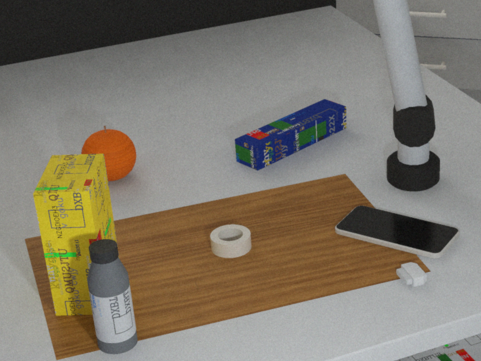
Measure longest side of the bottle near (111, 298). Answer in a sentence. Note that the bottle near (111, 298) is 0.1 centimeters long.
About 13.1 centimeters, going by the photo. Is 0.1 centimeters a typo?
